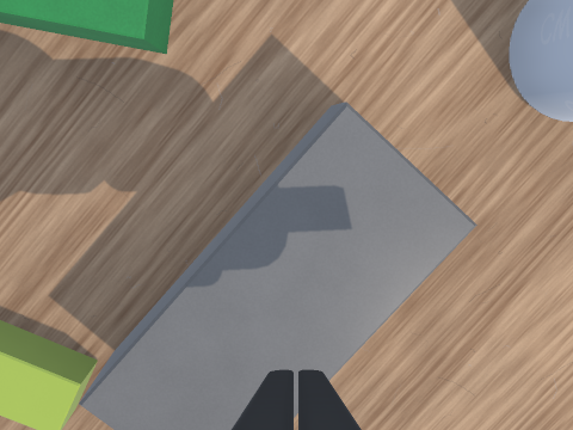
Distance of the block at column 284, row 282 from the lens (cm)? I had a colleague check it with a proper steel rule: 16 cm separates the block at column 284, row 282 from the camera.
16
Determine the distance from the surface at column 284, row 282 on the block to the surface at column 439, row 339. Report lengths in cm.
8.6
